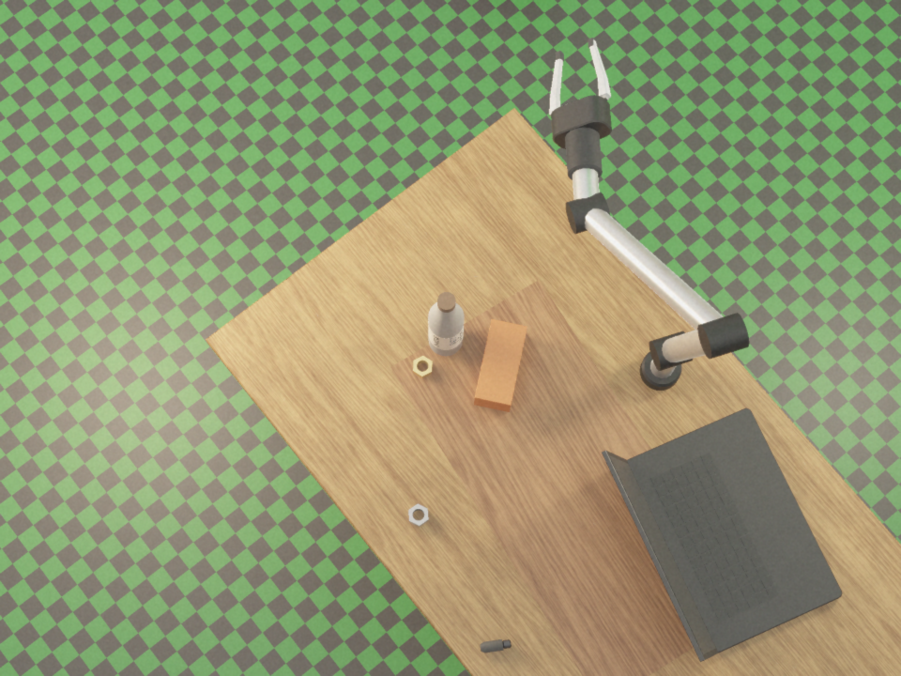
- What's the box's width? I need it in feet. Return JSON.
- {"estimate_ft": 0.2}
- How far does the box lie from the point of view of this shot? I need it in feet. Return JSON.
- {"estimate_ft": 8.7}
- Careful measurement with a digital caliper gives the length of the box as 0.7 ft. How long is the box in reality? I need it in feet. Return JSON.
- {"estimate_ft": 0.7}
